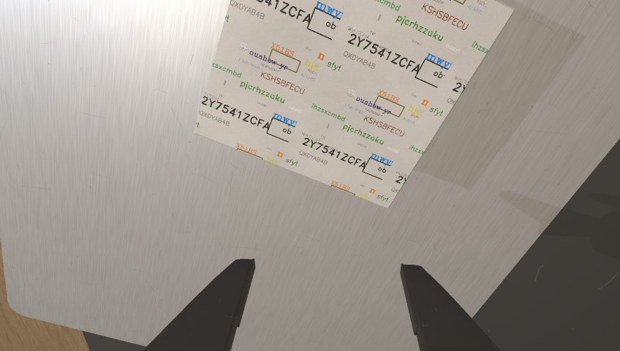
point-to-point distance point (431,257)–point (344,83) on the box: 8 inches.
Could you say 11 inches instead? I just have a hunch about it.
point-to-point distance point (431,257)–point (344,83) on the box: 8 inches.
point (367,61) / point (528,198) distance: 8 inches.
